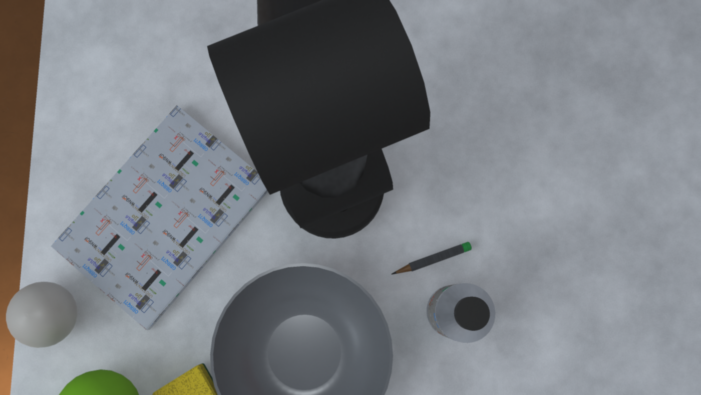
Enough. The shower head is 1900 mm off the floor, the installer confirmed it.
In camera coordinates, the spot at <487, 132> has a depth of 741 mm.
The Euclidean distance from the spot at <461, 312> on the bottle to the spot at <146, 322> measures 333 mm.
